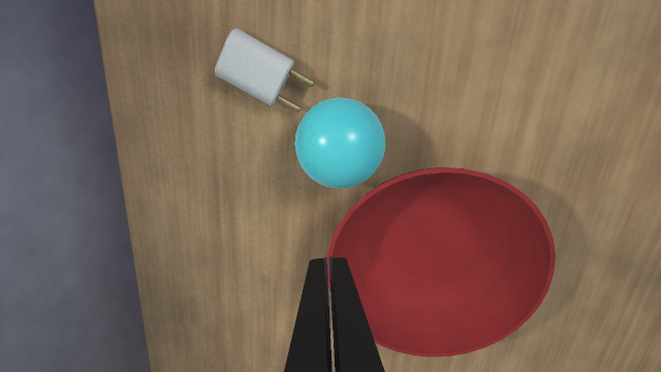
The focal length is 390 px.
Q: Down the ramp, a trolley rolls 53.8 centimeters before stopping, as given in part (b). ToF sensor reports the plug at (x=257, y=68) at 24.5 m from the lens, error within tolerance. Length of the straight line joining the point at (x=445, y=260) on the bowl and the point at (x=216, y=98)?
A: 20.8 centimeters
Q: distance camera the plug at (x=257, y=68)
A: Roughly 24.5 centimeters. The 24.5 m figure must have the wrong number or unit.
